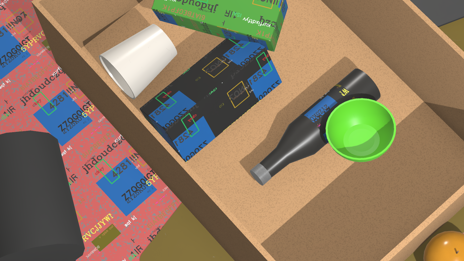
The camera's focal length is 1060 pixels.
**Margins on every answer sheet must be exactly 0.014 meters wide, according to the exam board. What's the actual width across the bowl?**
0.1 meters

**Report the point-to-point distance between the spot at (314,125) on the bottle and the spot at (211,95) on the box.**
0.16 meters

